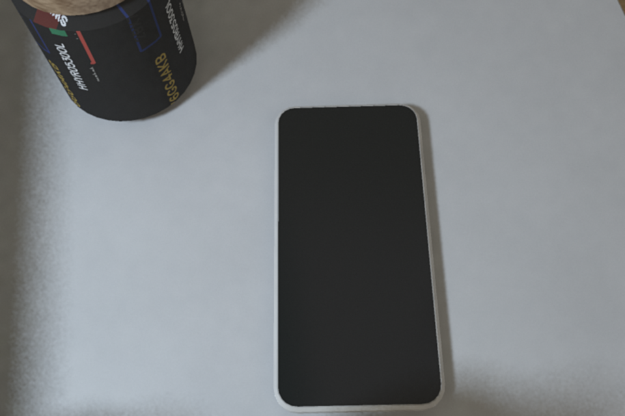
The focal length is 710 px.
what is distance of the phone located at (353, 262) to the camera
34.2 cm
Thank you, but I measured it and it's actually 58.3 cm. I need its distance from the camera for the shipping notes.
58.3 cm
